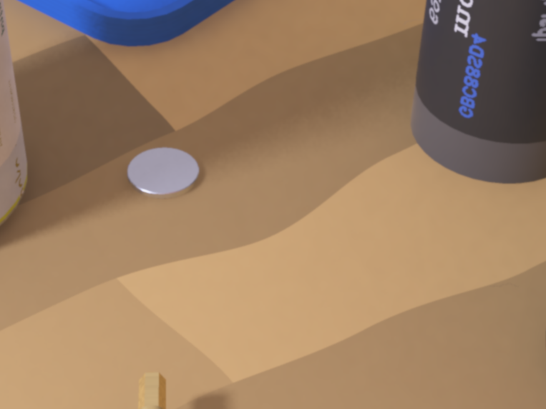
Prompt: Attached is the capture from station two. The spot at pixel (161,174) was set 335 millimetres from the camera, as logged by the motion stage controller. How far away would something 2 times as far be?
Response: 670 millimetres.

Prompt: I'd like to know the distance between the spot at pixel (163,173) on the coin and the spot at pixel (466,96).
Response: 88 millimetres.

